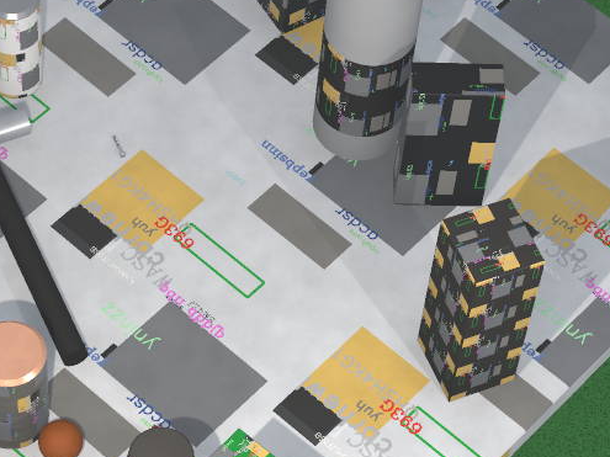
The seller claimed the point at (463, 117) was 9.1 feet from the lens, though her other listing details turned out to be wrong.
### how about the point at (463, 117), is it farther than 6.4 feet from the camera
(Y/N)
Y

